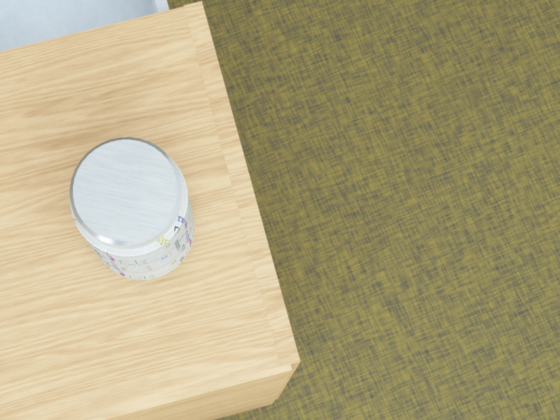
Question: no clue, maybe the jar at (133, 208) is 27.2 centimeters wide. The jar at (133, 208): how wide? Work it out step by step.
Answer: Depth ≈ 56.6 cm
Endpoints: (74, 221), (188, 196)
Apparent span = √((188 - 74)² + (221 - 196)²) = 117 px
Focal length ≈ 1050 px
Real span = depth · apparent span / focal length = 56.6 · 117 / 1050 = 6.3 cm
